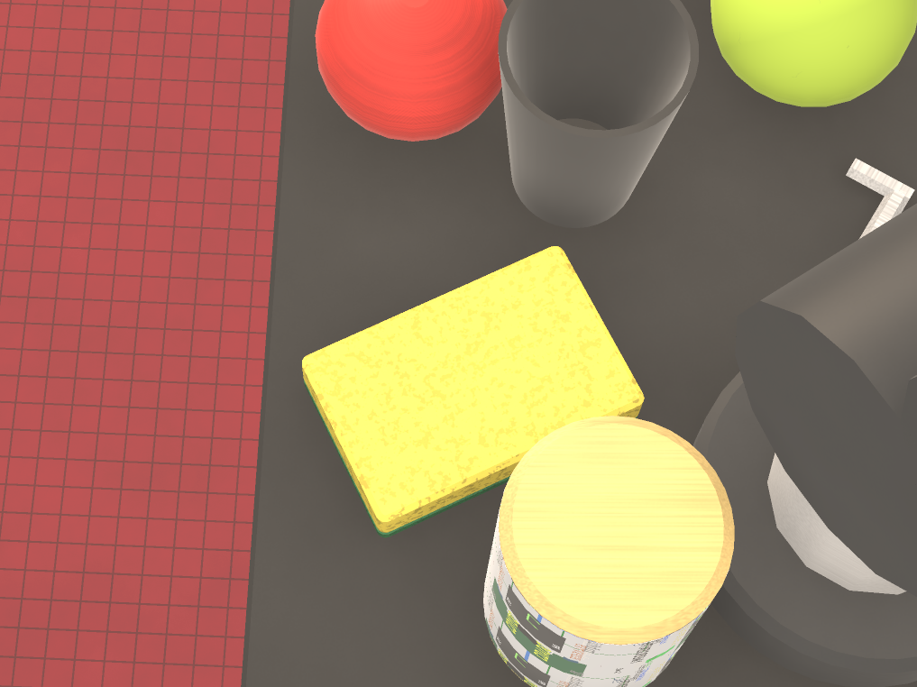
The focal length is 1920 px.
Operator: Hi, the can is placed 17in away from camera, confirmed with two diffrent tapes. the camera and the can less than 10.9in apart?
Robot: no
